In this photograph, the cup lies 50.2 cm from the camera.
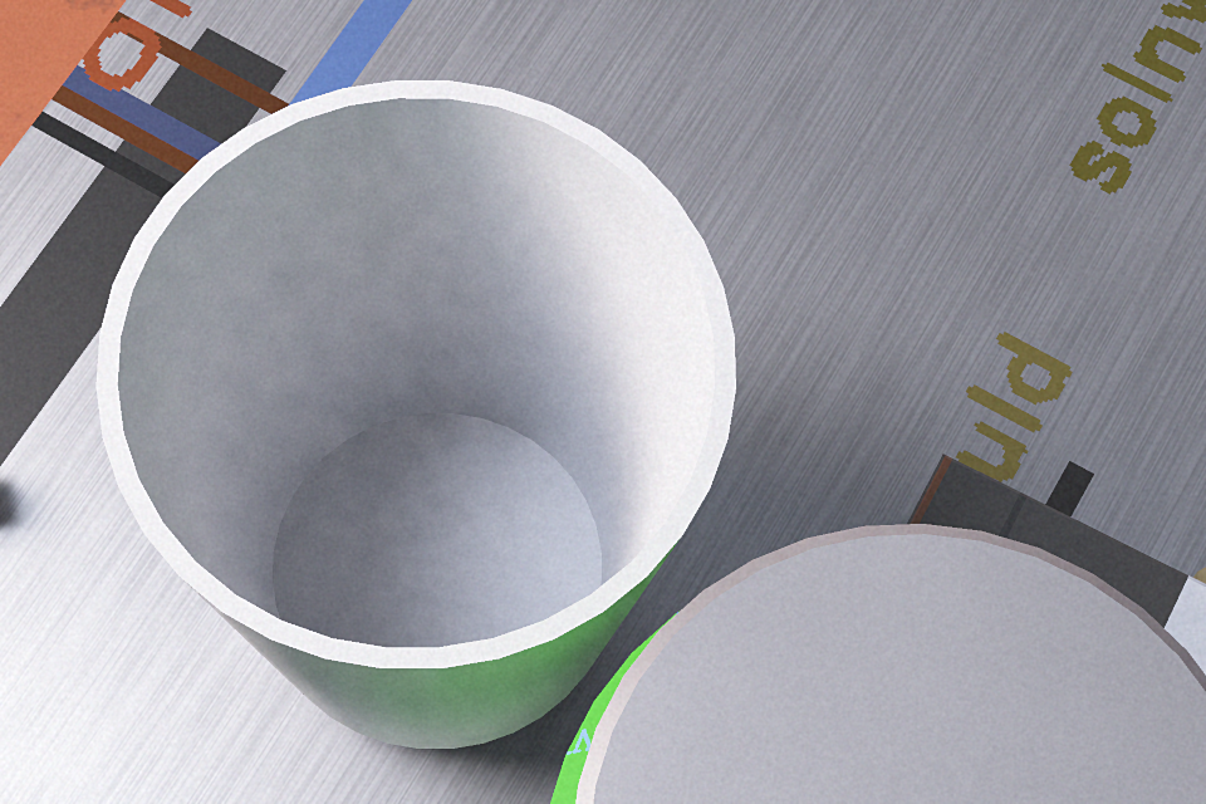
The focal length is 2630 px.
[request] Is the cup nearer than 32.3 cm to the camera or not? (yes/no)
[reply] No
